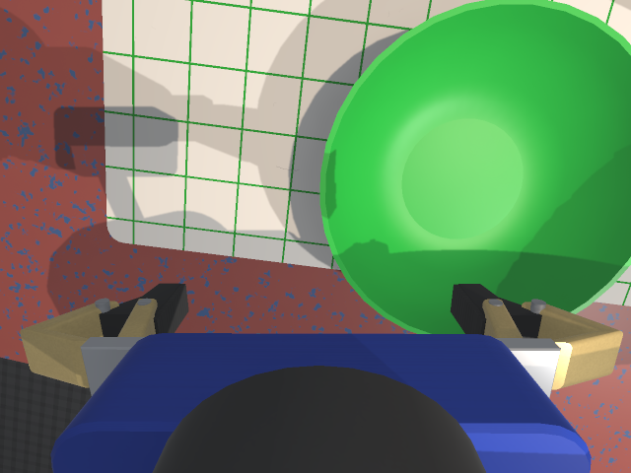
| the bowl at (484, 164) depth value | 0.238 meters |
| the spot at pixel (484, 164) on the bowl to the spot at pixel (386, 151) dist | 0.063 meters |
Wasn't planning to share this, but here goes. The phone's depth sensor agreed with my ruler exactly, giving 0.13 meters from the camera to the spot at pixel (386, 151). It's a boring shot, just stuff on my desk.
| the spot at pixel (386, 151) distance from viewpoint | 0.13 meters |
